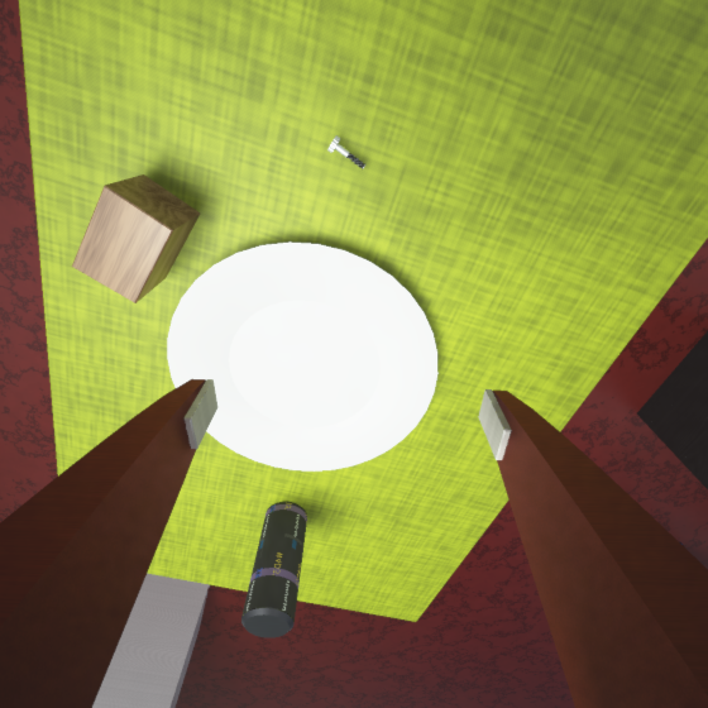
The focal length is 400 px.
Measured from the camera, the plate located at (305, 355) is 395 mm away.
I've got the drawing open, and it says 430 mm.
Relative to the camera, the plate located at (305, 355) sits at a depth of 430 mm.
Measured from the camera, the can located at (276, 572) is 464 mm away.
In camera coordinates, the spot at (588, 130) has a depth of 325 mm.
